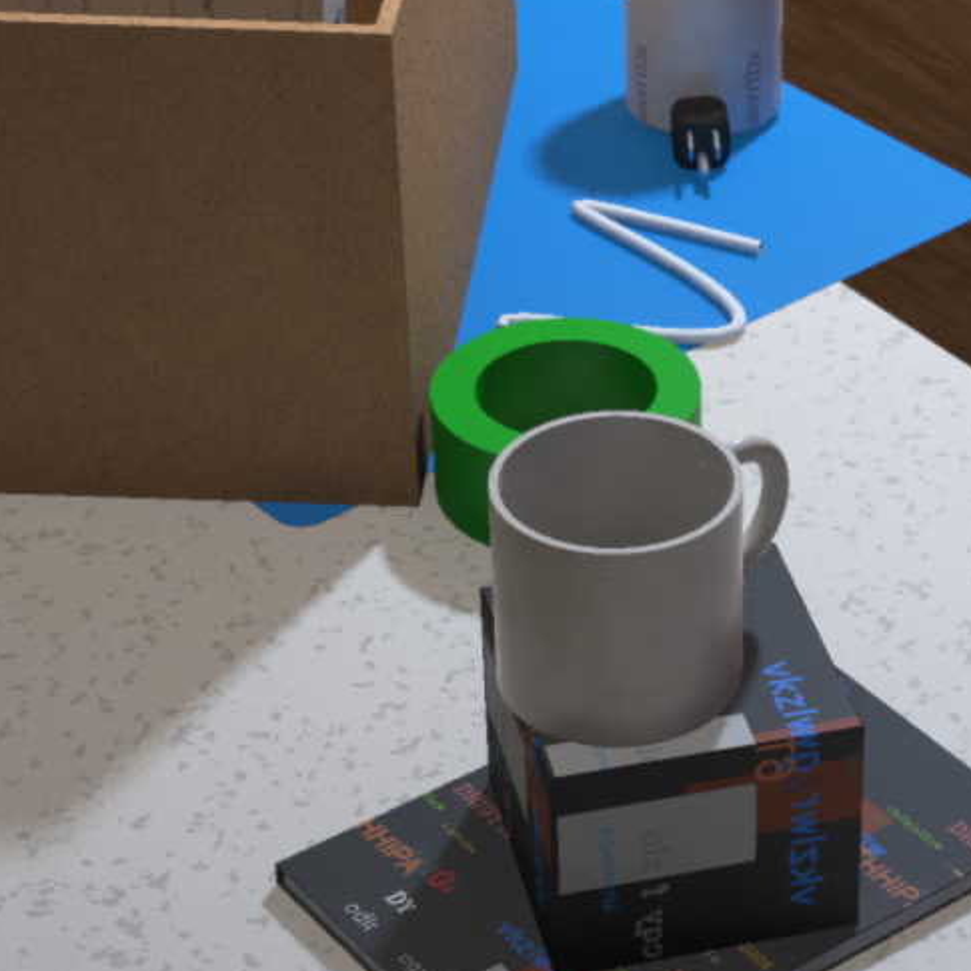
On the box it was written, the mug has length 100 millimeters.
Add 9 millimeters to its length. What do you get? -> 109 millimeters
